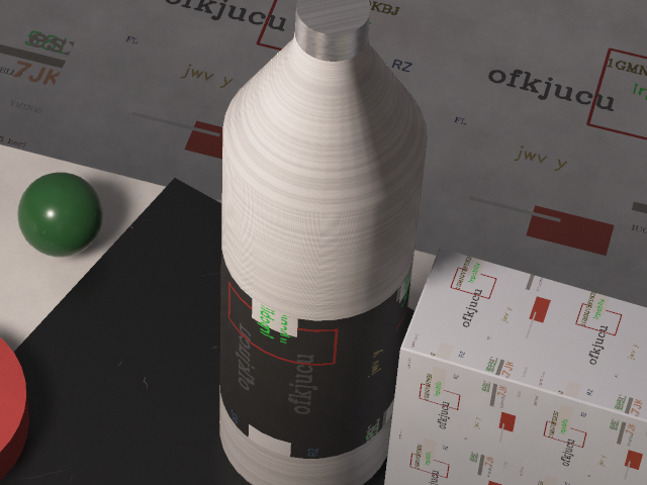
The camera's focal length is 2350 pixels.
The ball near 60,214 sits 122 cm from the camera.
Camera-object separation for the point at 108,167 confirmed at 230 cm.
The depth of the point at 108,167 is 230 cm.
